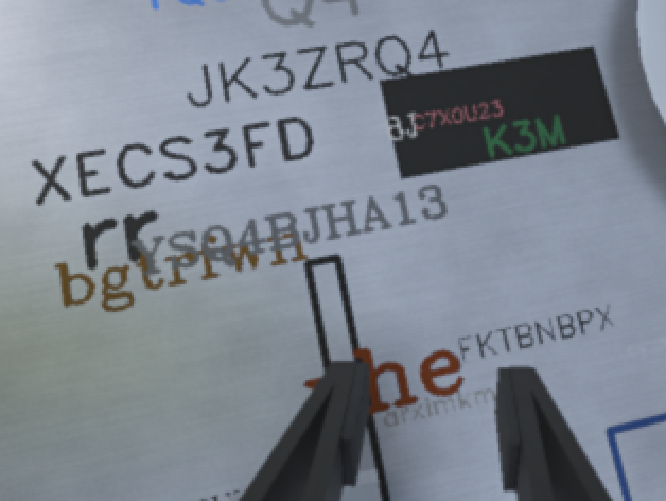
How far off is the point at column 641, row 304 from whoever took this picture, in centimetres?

20.2 cm.

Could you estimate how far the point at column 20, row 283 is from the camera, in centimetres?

21.3 cm.

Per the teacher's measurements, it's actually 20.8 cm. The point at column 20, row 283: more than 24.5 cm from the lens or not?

No.

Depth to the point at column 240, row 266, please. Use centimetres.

20.6 cm.

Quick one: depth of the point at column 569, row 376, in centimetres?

19.4 cm.

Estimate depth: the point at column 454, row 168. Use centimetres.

20.8 cm.

